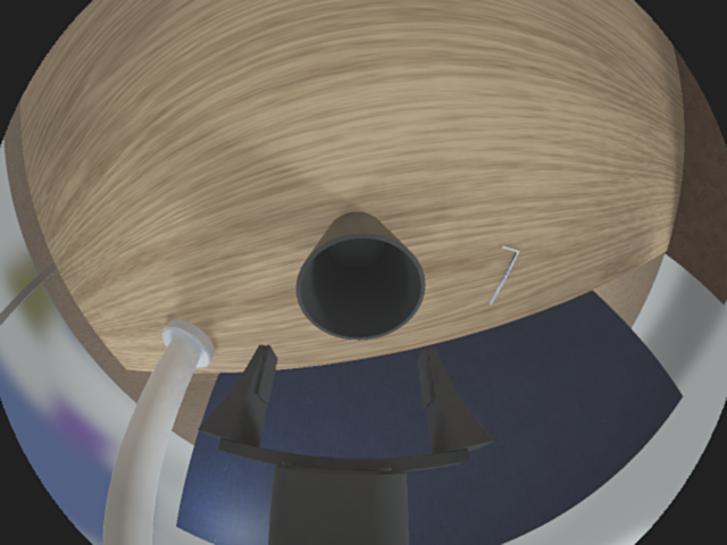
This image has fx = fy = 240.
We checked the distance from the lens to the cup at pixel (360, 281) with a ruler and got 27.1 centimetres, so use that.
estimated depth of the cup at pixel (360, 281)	27.1 centimetres
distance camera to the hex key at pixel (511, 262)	30.4 centimetres
